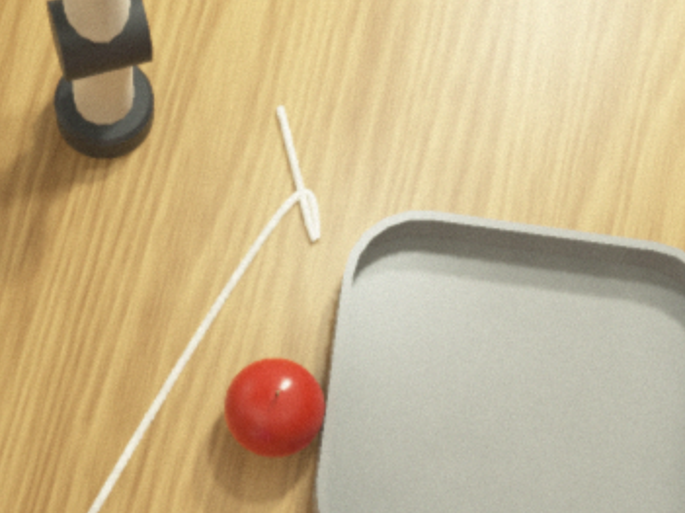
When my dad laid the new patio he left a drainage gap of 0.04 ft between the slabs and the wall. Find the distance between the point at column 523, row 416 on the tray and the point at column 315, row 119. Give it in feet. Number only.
1
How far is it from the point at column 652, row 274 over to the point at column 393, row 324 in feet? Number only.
0.7
